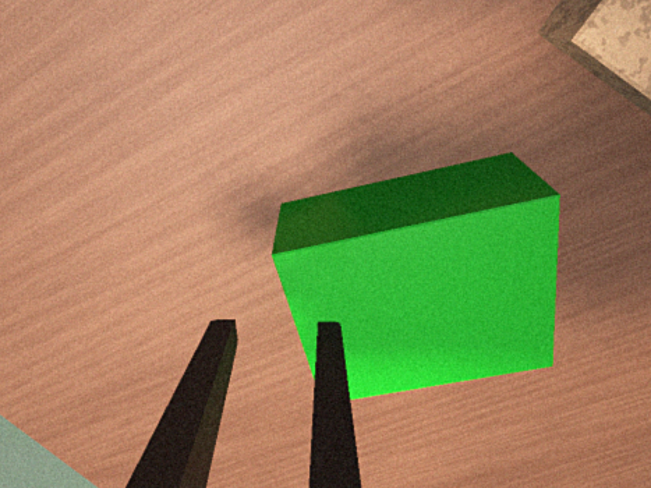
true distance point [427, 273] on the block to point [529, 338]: 3.7 cm
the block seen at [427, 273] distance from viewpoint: 11.4 cm
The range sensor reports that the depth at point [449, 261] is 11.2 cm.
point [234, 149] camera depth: 13.1 cm
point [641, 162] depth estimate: 13.4 cm
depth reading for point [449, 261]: 11.2 cm
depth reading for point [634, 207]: 14.1 cm
